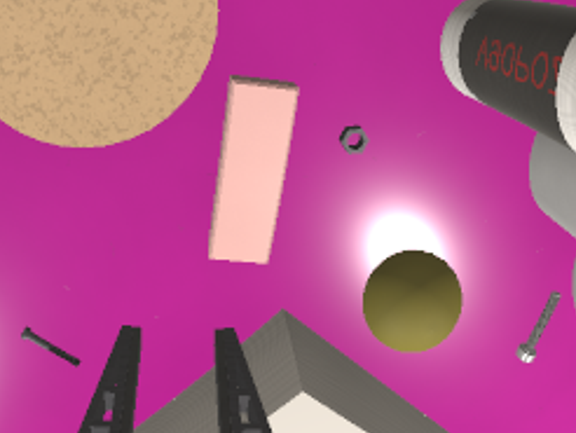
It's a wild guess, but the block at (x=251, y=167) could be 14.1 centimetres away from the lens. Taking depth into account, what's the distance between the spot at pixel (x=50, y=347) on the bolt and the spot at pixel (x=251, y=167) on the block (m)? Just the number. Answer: 0.128
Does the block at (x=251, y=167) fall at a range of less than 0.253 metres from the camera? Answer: Yes.
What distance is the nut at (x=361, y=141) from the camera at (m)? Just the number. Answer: 0.197
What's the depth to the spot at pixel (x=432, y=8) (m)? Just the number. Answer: 0.183
